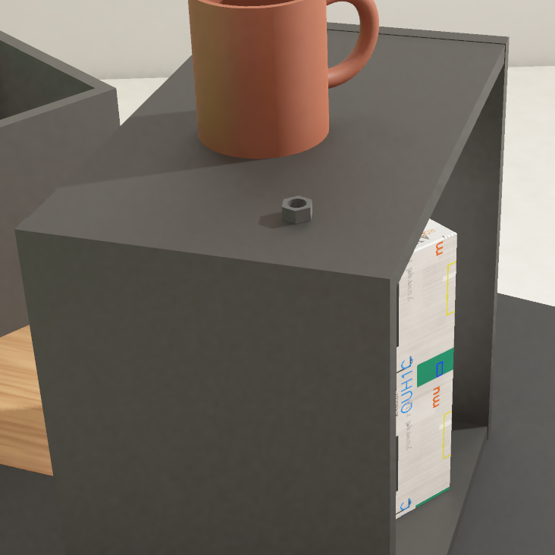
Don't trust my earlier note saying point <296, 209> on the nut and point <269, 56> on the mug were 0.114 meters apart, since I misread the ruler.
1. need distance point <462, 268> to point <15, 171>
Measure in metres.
approx. 0.353 meters
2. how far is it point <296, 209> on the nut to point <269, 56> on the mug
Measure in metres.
approx. 0.082 meters
